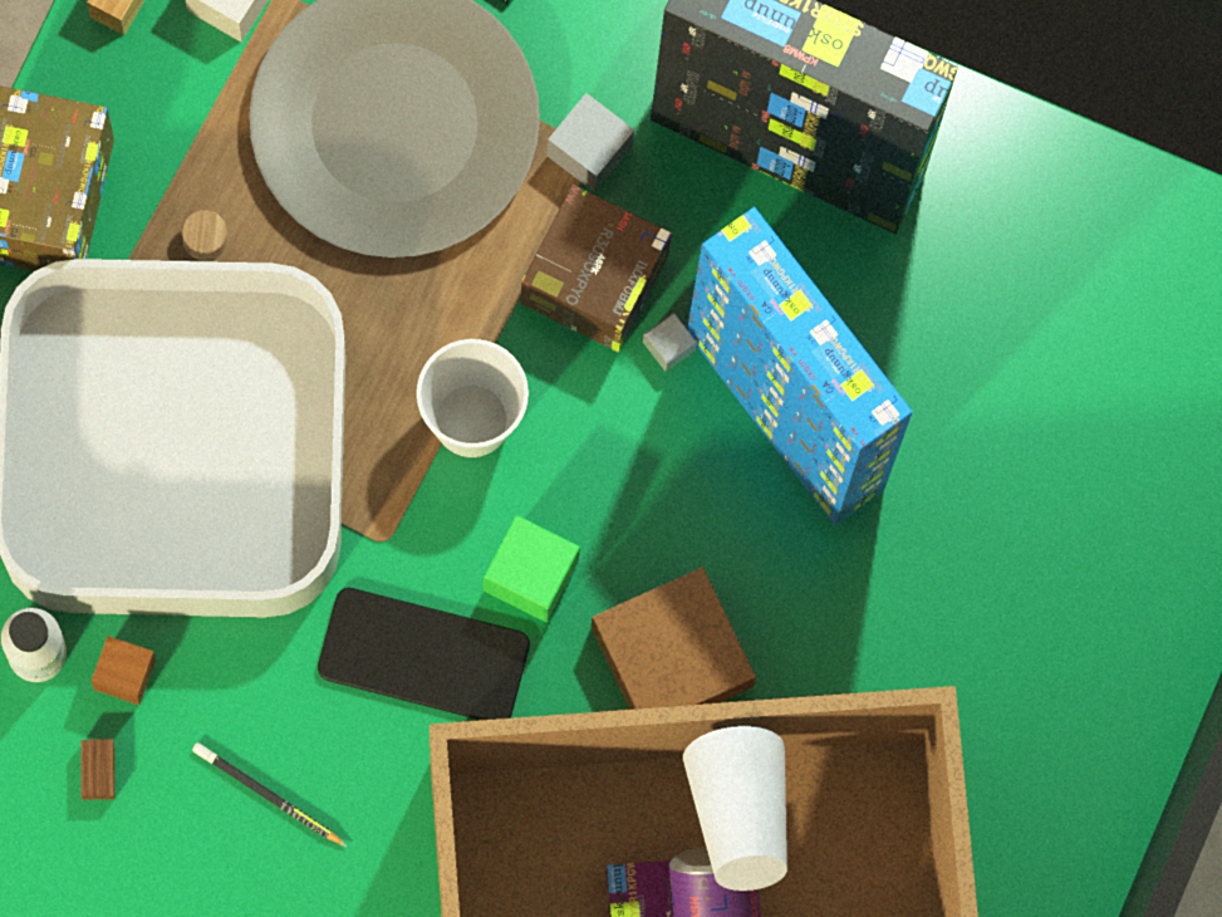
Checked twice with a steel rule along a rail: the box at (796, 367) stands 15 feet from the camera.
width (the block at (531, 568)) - 0.2 feet.
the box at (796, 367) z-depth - 15 feet.
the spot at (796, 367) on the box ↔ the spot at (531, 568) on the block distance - 1.2 feet.
